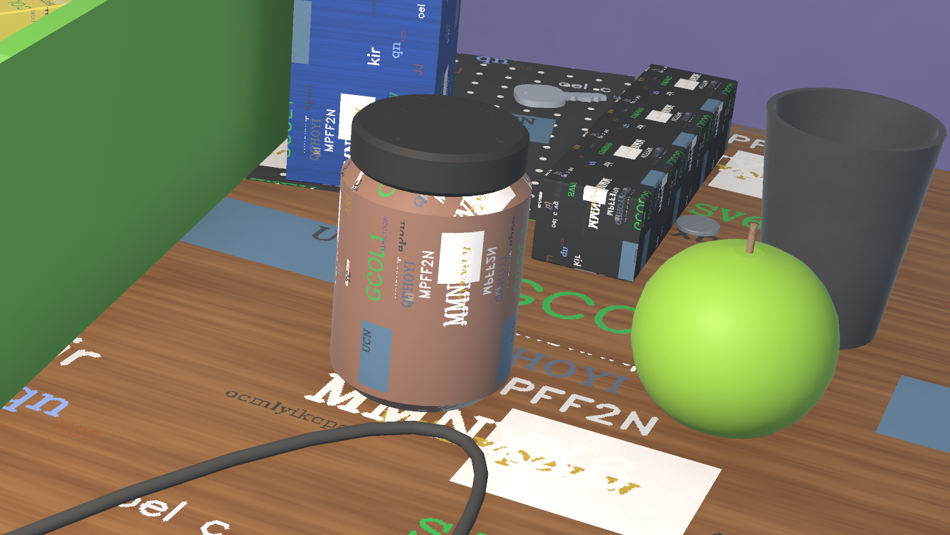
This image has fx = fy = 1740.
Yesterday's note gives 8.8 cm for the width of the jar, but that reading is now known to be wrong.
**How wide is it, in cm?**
6.4 cm, roughly.

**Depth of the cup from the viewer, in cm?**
Roughly 64.3 cm from the viewpoint.

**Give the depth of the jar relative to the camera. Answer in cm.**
Looks like 57.4 cm.

